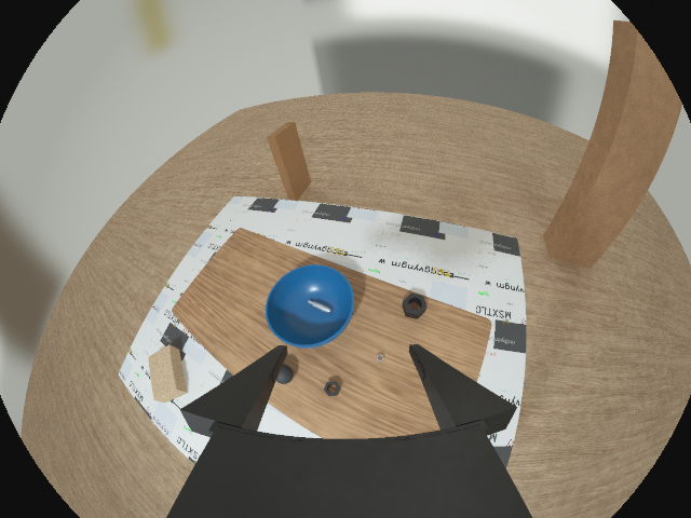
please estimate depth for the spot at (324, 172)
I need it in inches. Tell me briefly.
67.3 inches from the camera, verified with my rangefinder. 67.3 inches, as you mentioned.
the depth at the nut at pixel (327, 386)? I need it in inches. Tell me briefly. The camera is 10.1 inches from the nut at pixel (327, 386).
